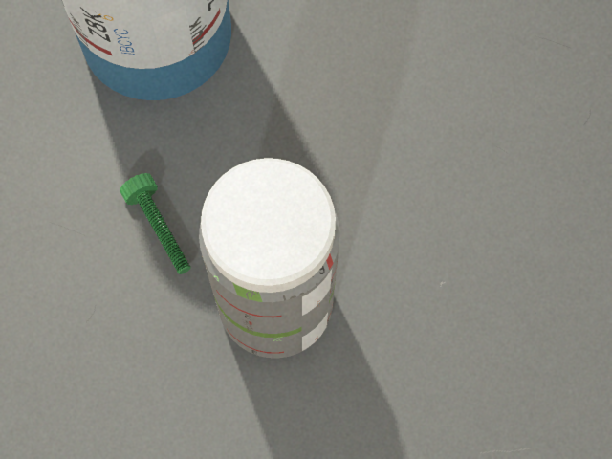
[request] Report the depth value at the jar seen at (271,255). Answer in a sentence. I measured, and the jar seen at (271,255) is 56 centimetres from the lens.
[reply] You said it's 56 centimetres.
